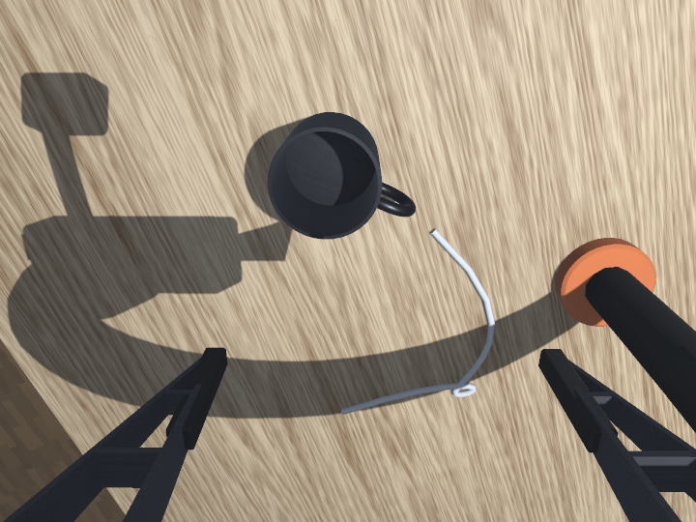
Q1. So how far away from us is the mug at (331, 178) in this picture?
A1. around 46.7 centimetres

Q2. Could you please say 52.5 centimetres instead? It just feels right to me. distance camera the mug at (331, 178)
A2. around 46.7 centimetres

